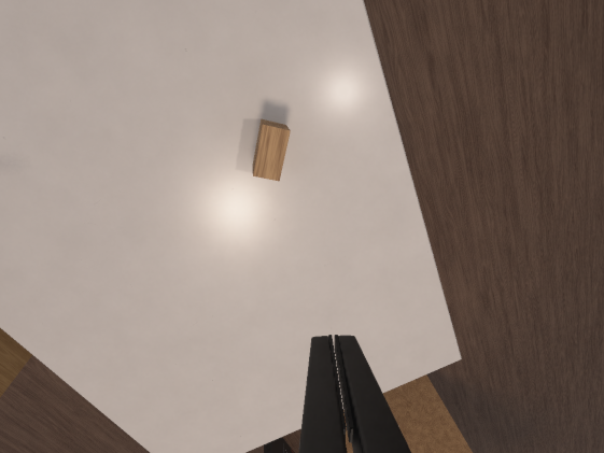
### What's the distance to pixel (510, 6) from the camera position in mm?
around 1130 mm

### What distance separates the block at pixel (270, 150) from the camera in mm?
around 360 mm

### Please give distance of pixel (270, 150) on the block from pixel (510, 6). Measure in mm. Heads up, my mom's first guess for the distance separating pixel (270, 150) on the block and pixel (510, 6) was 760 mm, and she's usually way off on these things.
around 1257 mm

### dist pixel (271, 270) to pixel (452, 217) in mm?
around 1204 mm

